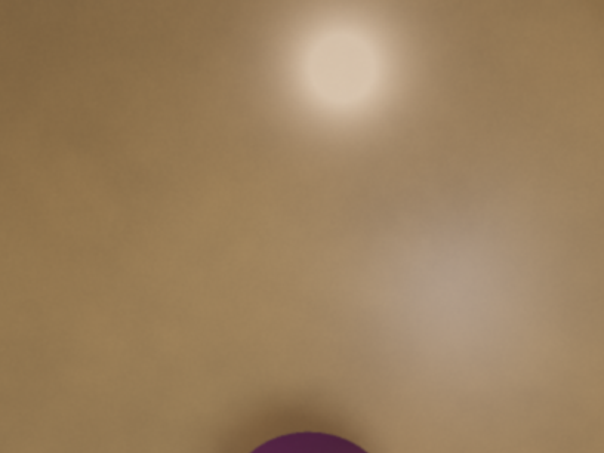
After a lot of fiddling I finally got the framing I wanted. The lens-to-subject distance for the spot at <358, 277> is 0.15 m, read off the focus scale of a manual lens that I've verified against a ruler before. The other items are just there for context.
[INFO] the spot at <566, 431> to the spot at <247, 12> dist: 0.122 m
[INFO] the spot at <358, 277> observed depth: 0.15 m
